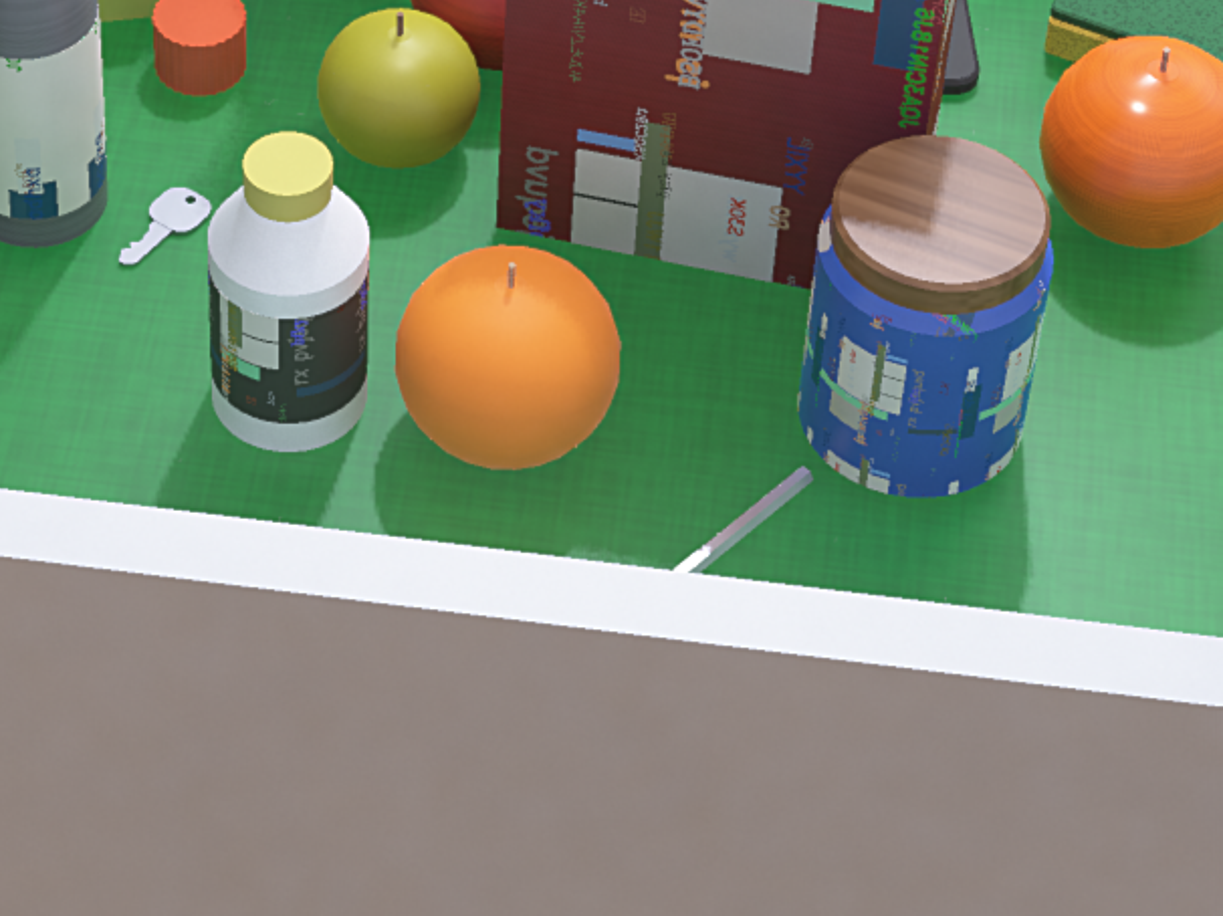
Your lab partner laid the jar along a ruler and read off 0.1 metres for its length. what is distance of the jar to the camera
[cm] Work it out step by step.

Real span = 10.0 cm (from the question)
Edge pixels: (900, 495), (951, 138)
Span in pixels = √((951 - 900)² + (495 - 138)²) = 361 px
Focal length ≈ 4010 px
Depth = focal length · real span / span in pixels = 4010 · 10.0 / 361 = 111.1 cm
